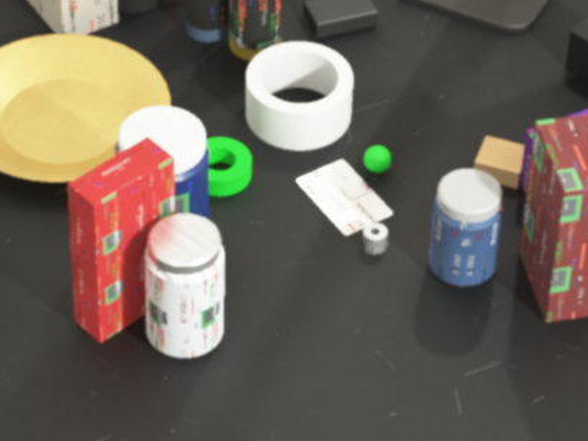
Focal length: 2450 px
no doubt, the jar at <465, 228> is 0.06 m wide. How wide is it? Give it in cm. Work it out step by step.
Real size = 6.0 cm (given)
No estimate is needed, so the answer is 6.0 cm.
